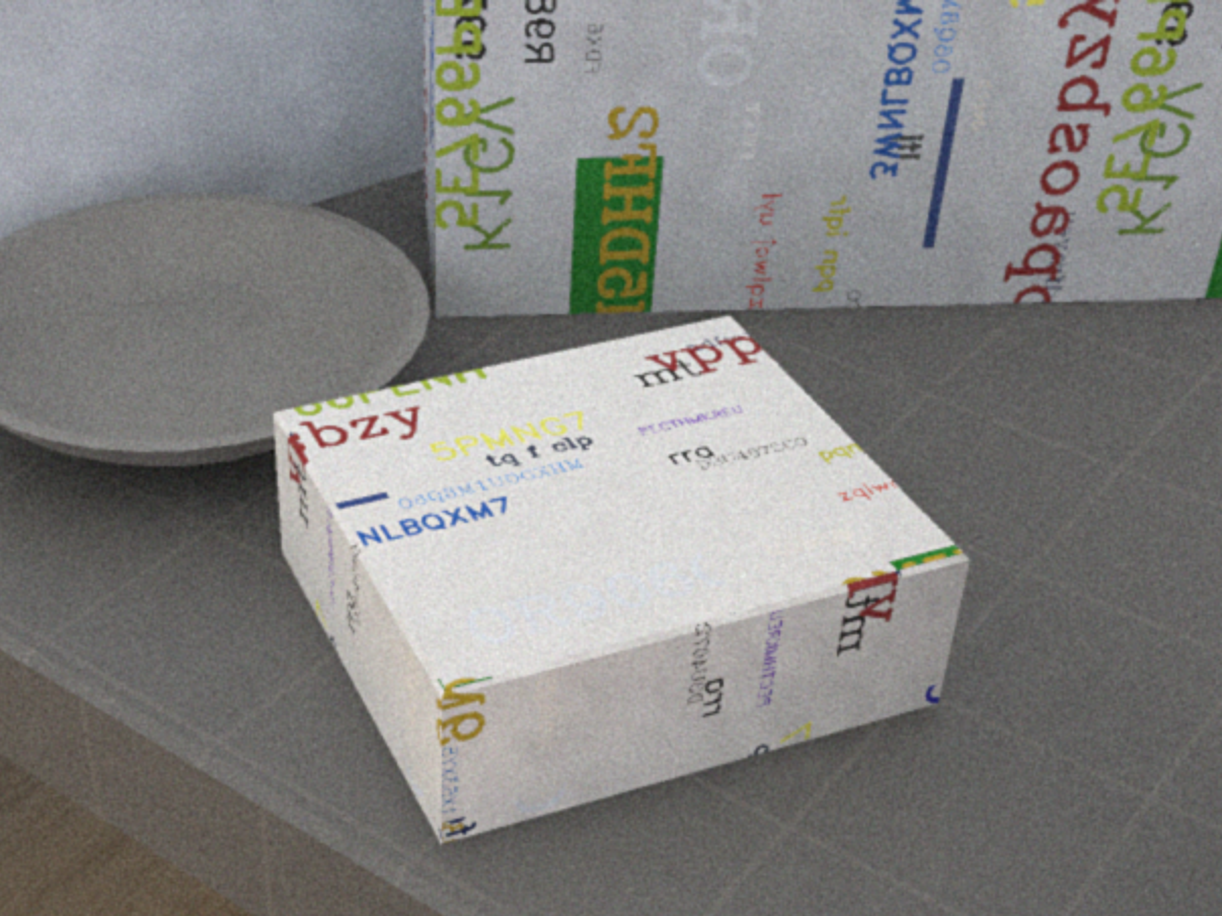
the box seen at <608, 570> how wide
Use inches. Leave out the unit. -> 3.4
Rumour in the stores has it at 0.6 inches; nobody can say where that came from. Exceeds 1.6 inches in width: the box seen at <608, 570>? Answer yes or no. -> Yes.
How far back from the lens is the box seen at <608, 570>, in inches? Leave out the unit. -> 10.8
